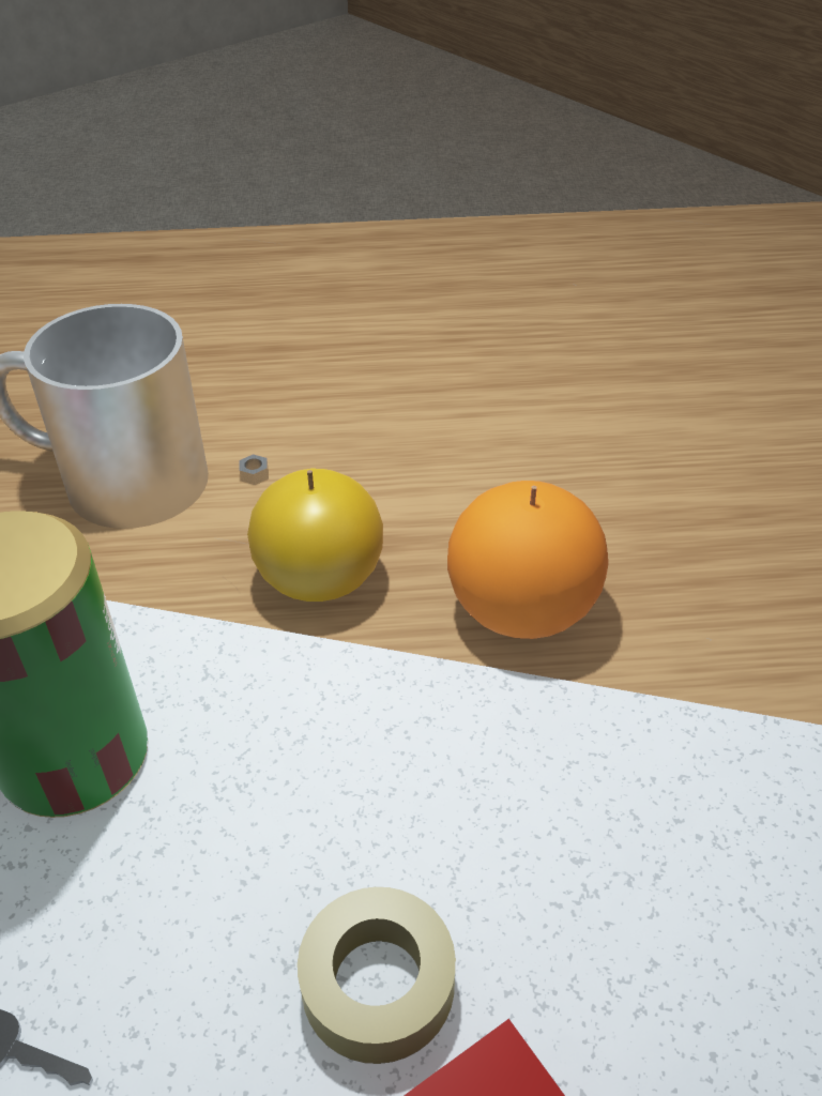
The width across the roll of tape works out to 5.6 centimetres.
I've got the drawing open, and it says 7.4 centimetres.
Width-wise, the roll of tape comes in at 7.4 centimetres.
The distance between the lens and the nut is 79.3 centimetres.
